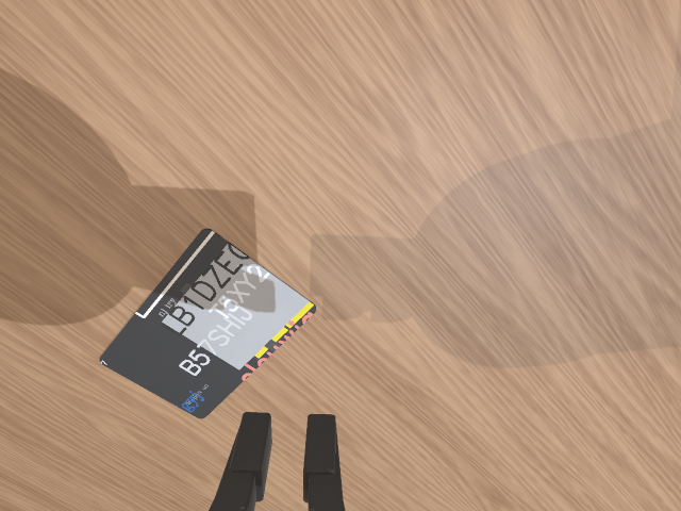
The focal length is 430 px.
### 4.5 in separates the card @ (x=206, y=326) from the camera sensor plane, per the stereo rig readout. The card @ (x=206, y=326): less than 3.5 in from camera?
no

